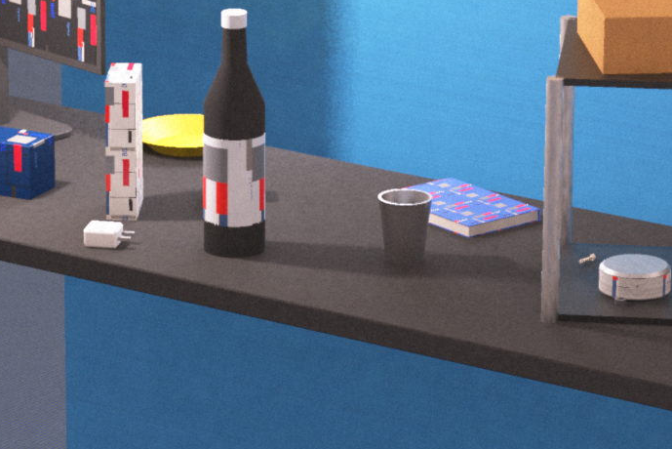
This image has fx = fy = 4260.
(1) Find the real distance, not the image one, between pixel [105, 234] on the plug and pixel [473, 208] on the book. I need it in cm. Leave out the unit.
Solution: 48
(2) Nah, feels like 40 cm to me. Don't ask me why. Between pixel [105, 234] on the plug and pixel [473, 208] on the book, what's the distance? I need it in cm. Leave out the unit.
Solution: 48
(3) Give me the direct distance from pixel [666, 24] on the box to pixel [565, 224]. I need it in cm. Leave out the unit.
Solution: 41
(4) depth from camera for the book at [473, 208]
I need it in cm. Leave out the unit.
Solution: 538
